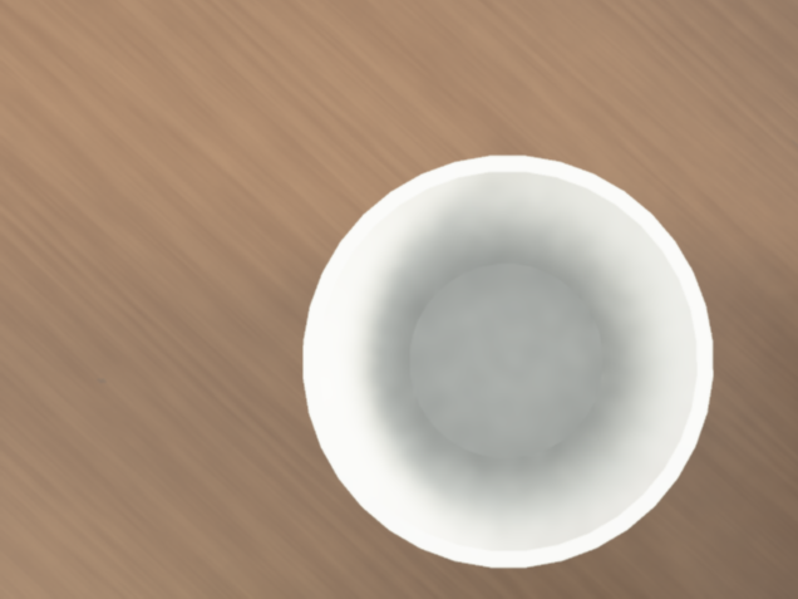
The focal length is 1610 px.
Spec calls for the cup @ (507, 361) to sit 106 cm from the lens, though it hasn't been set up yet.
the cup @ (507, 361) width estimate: 8 cm
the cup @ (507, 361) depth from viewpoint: 42 cm
